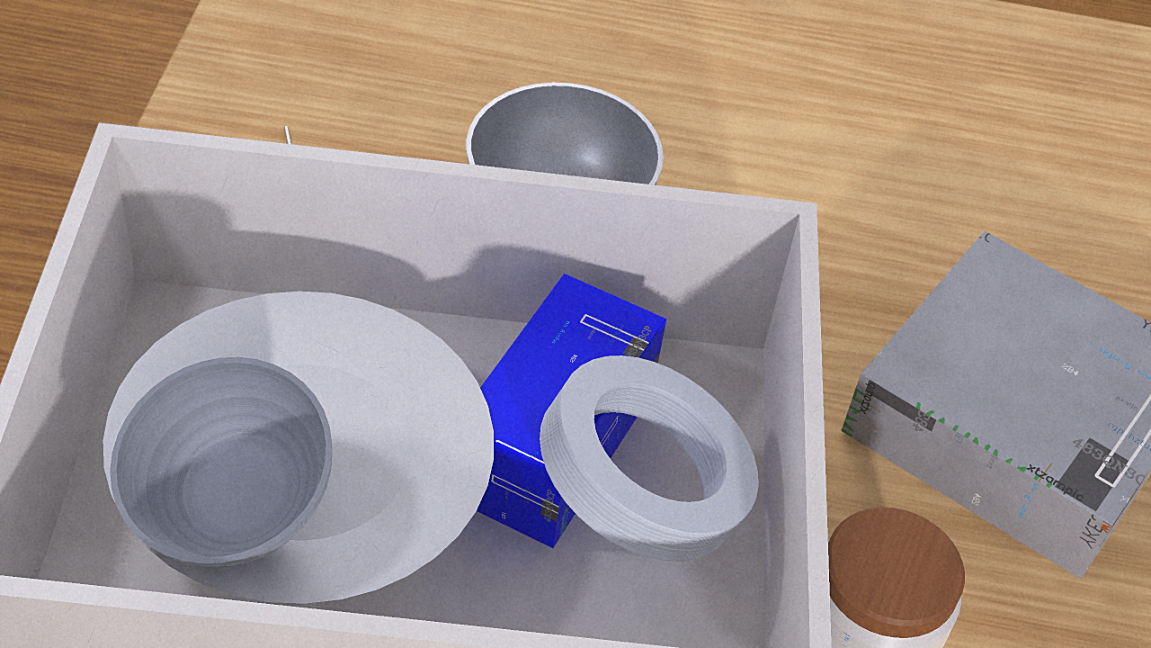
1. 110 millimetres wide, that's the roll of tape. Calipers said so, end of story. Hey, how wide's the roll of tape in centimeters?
11 cm wide.
